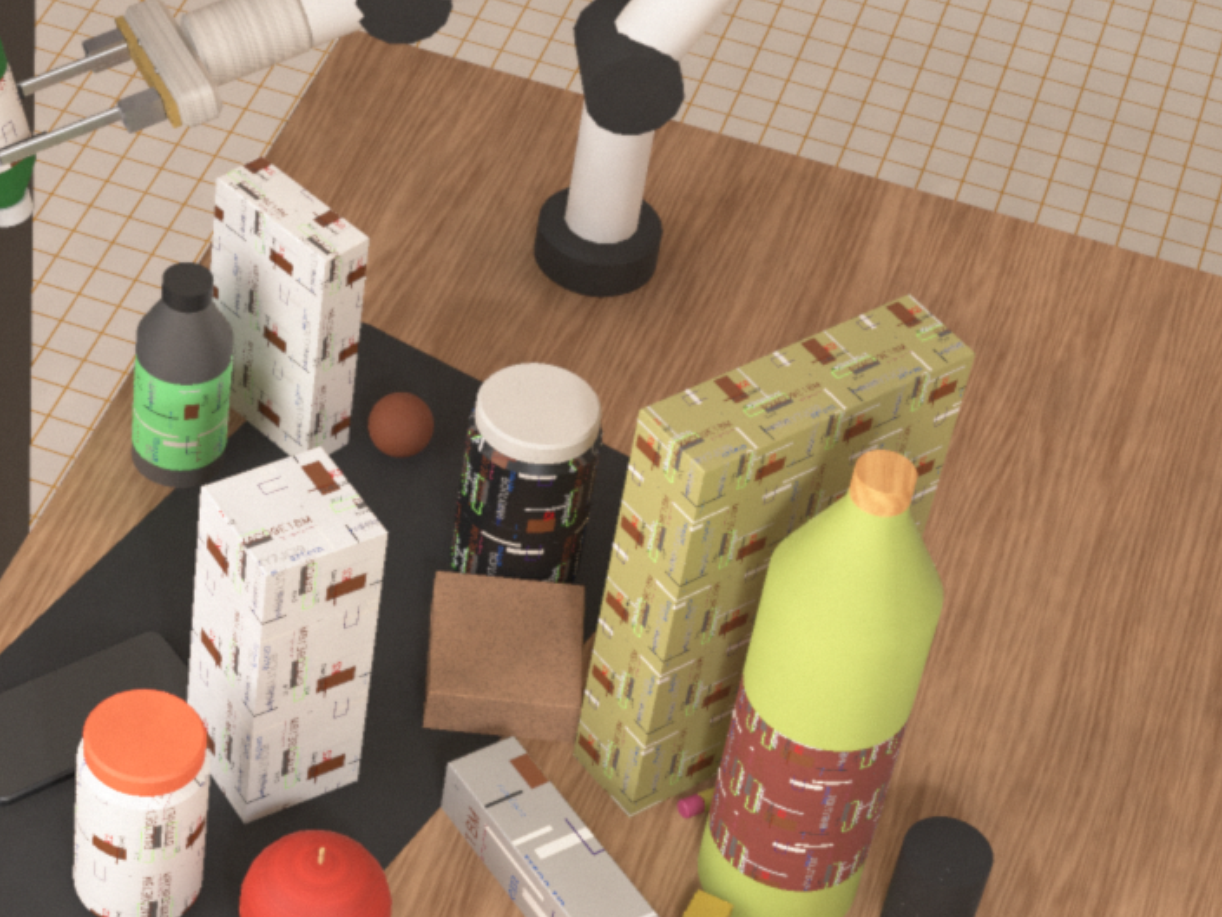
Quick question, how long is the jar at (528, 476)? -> Around 0.12 meters
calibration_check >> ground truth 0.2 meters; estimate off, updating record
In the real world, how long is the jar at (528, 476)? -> 0.2 meters
